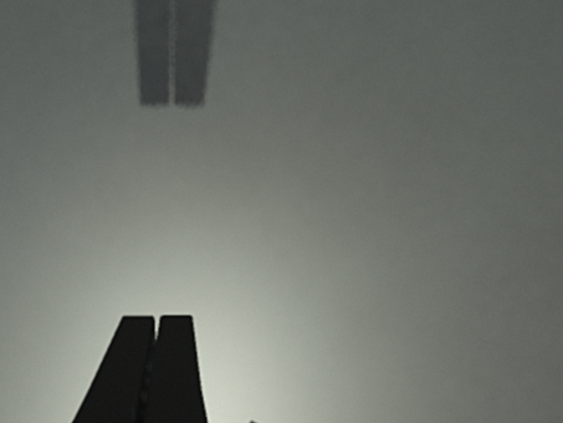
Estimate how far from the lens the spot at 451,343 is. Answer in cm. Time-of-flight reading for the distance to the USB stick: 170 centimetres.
Approximately 16.8 cm.
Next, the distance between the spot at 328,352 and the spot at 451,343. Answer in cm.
Approximately 3.4 cm.
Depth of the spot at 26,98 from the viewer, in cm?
Approximately 12.6 cm.
